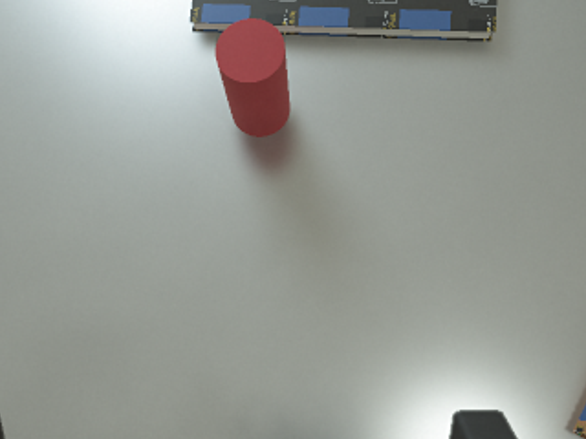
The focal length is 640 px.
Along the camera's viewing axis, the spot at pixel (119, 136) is 45.9 cm out.
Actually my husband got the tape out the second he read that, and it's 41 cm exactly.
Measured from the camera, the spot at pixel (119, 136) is 41 cm away.
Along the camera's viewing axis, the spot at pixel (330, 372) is 36.2 cm out.
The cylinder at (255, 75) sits 34.4 cm from the camera.
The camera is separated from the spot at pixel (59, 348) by 37.1 cm.
